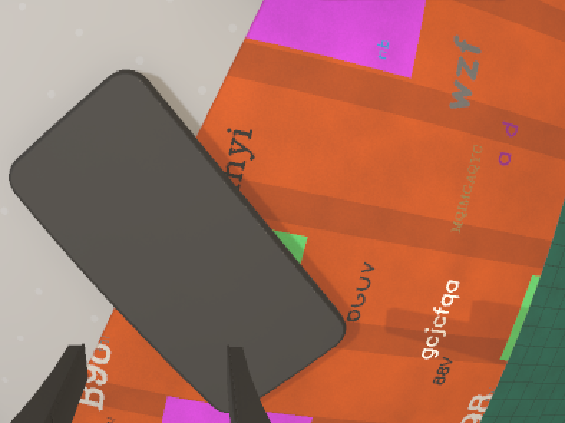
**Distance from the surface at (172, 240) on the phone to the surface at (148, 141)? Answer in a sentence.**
From the surface at (172, 240) on the phone to the surface at (148, 141) it is 4.2 cm.

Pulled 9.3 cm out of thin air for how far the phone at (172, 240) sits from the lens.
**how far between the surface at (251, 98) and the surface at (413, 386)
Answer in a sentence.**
A string stretched from the surface at (251, 98) to the surface at (413, 386) would measure 16.7 cm.

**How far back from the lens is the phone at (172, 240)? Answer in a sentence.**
Seen from the camera, the phone at (172, 240) lies at a depth of 21.3 cm.

